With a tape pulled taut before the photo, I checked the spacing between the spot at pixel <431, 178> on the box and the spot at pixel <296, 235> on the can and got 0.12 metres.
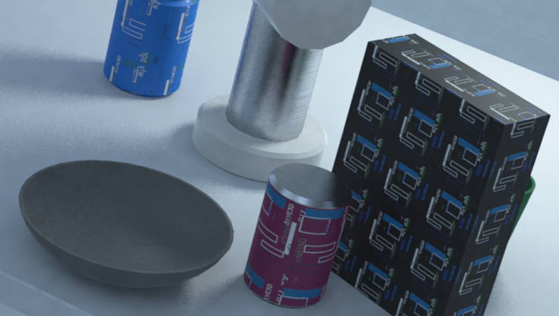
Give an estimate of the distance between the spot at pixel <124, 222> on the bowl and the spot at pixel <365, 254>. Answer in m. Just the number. 0.21
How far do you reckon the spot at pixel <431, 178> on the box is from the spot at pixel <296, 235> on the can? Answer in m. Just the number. 0.12
